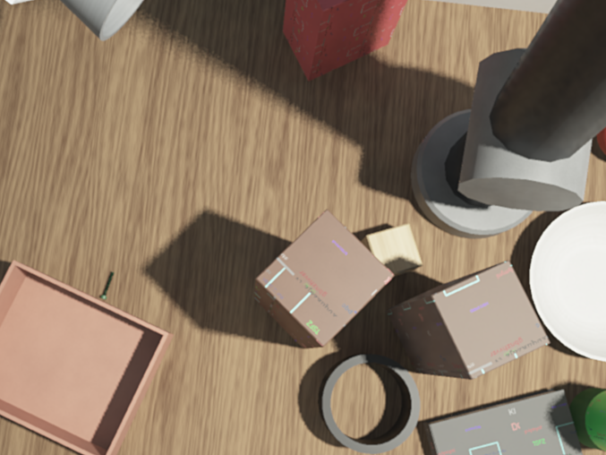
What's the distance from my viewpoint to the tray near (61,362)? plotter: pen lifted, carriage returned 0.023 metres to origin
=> 0.737 metres.
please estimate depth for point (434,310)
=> 0.588 metres.
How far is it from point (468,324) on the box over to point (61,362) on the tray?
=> 0.403 metres.
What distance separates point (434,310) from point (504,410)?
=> 0.207 metres.
